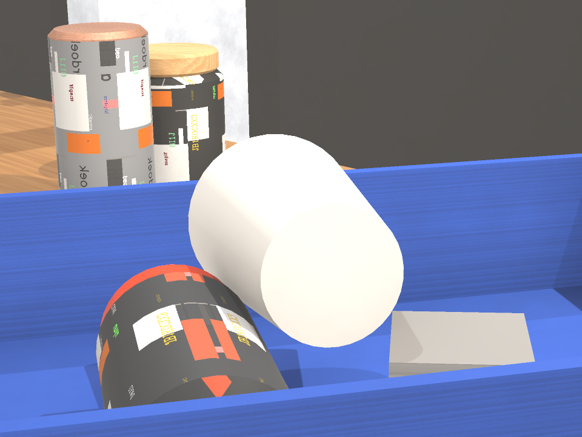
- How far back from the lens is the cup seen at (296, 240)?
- about 432 mm
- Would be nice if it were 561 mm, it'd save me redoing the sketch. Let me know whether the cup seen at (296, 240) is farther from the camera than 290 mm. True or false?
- true
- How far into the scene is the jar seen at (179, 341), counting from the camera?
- about 408 mm
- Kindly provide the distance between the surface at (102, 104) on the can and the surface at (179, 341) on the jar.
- about 398 mm
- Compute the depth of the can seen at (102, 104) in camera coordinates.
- about 779 mm
